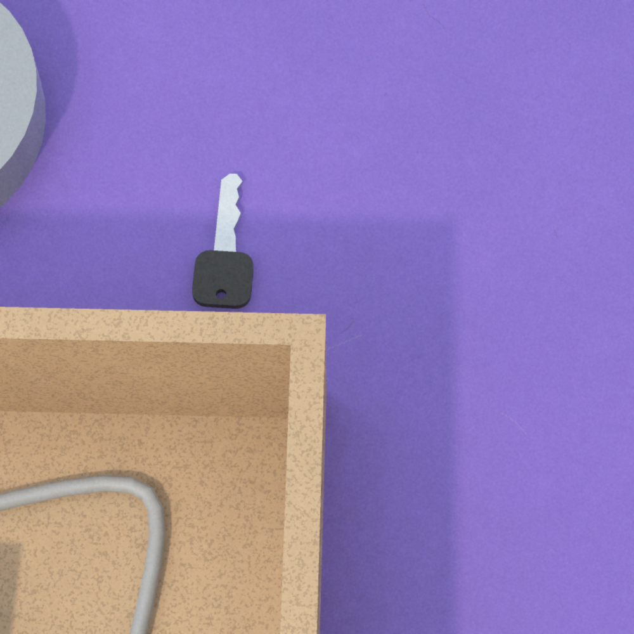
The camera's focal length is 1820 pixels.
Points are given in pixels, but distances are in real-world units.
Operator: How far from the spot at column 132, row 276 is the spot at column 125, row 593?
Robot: 0.125 metres
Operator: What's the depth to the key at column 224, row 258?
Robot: 0.701 metres
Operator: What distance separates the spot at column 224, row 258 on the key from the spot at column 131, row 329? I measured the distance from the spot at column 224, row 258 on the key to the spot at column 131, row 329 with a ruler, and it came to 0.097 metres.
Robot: 0.097 metres
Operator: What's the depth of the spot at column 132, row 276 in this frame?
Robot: 0.703 metres
